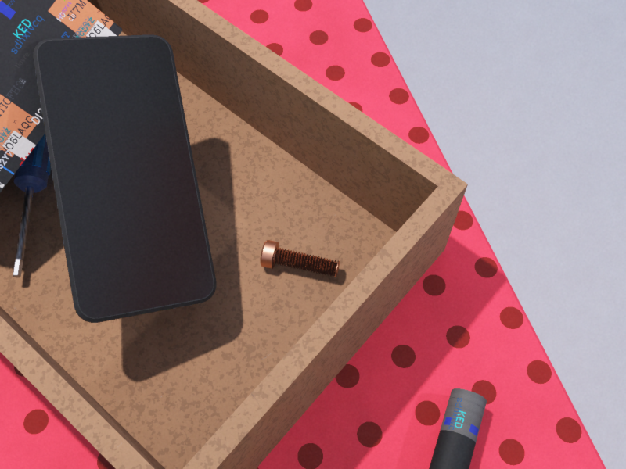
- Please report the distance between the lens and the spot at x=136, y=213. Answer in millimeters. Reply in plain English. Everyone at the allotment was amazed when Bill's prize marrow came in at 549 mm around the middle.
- Approximately 346 mm.
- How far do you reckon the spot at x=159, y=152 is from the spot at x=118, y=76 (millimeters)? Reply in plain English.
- Estimated: 43 mm.
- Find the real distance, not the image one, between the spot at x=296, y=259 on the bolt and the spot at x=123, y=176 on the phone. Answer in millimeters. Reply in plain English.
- Estimated: 104 mm.
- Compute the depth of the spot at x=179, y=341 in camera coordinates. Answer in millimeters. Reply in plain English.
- Maybe 380 mm.
